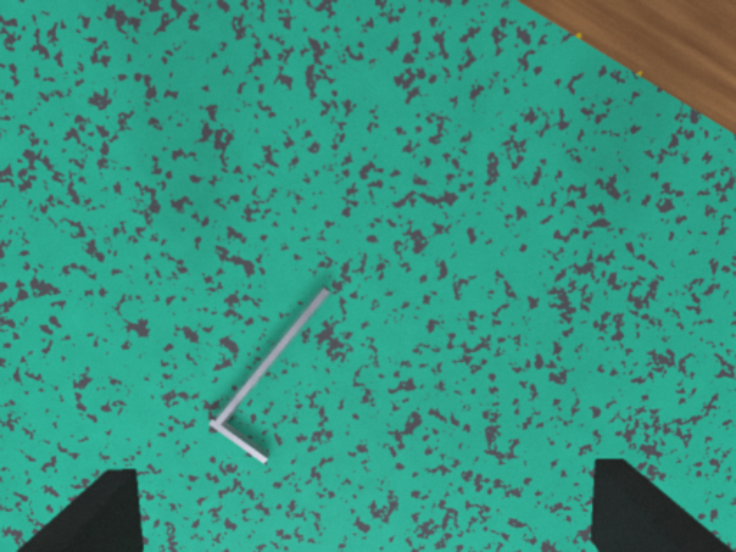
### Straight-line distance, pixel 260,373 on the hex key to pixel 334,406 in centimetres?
2.6 cm.

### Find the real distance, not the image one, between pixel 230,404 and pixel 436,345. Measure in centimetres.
6.7 cm.

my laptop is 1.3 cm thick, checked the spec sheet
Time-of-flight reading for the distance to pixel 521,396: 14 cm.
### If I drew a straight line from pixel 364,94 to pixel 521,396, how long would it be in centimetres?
10.4 cm.

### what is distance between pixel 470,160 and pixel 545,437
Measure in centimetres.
9.2 cm.

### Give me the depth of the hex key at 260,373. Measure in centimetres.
13.3 cm.

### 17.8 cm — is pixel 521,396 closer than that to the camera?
Yes.

